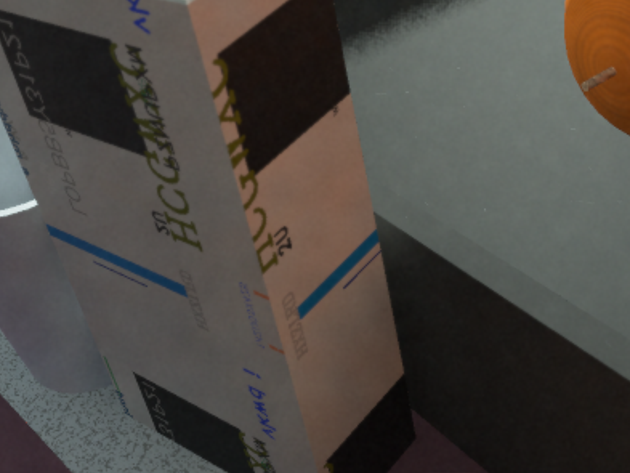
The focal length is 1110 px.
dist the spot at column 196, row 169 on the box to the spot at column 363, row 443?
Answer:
about 0.102 meters
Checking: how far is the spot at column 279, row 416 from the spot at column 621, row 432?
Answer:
about 0.083 meters
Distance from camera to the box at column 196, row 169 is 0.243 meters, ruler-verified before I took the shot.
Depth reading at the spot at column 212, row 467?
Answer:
about 0.341 meters
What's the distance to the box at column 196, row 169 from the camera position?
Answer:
0.243 meters
